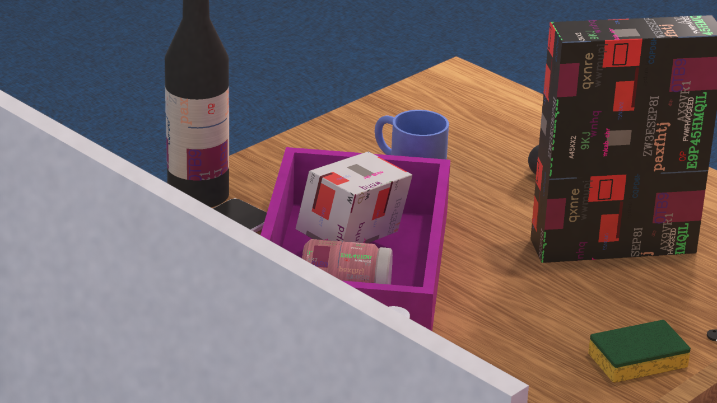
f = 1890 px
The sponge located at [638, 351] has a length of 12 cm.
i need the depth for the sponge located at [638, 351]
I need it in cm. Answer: About 242 cm
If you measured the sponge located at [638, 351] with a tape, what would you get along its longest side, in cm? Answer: 12 cm
